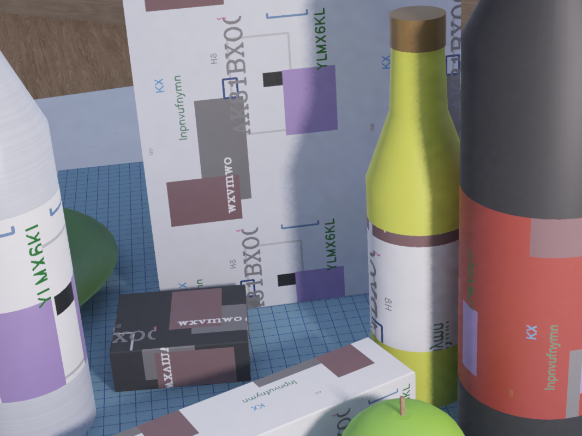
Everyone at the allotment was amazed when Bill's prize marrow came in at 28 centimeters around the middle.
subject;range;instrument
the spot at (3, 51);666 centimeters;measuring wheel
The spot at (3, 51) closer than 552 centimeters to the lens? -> No
